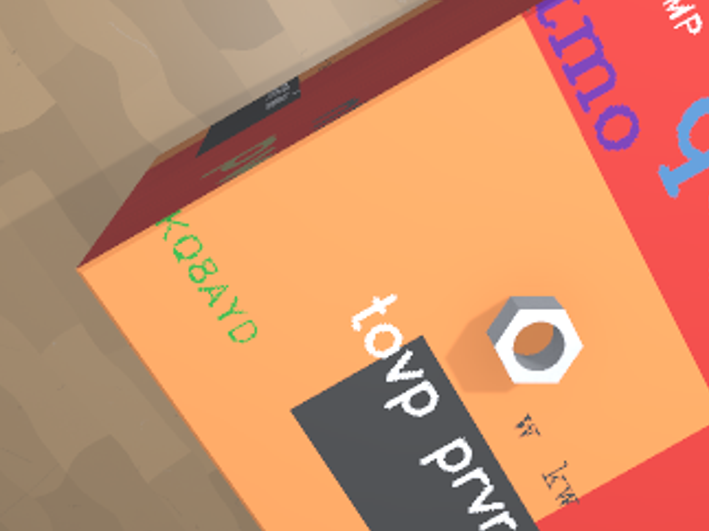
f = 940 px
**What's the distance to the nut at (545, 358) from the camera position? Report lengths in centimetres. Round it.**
Around 16 cm

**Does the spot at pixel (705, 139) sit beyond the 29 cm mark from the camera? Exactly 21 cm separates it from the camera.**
No

